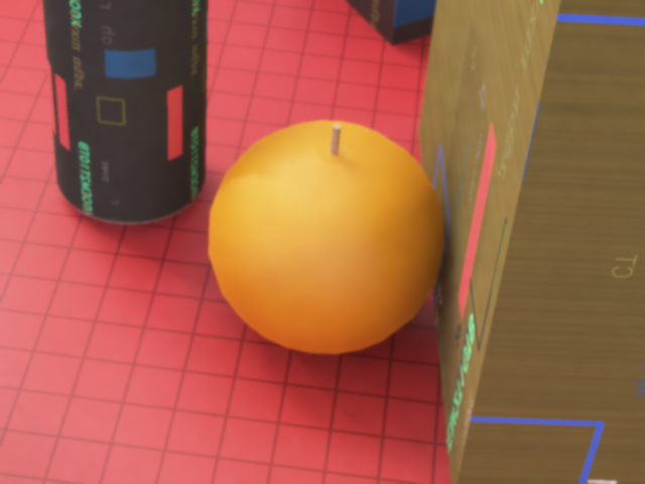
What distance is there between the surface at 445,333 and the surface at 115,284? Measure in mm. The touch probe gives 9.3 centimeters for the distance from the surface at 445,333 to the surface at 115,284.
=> Measured point to point, the surface at 445,333 and the surface at 115,284 are 93 millimetres apart.
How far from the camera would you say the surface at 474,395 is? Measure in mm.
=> The surface at 474,395 has a depth from the camera of 319 millimetres.
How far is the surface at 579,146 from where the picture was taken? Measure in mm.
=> The surface at 579,146 has a depth from the camera of 268 millimetres.
